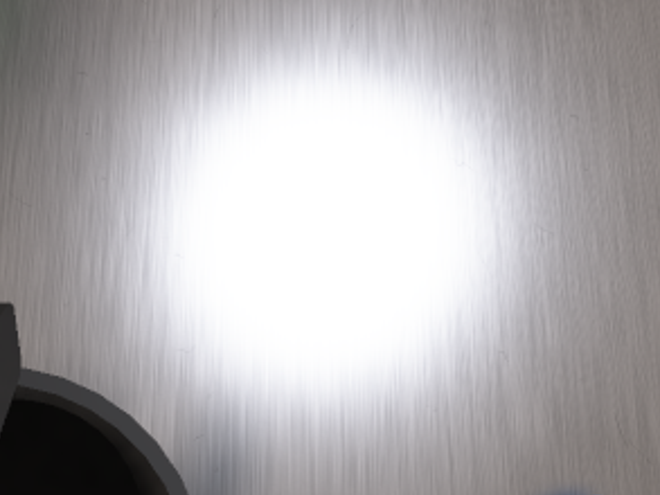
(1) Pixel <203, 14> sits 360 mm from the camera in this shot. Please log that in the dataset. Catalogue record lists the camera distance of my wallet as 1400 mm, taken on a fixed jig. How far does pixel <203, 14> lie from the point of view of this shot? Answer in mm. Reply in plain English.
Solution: Pixel <203, 14> is at a depth of 360 mm.
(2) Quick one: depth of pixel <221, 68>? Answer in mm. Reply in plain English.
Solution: The camera sees pixel <221, 68> at a depth of 358 mm.
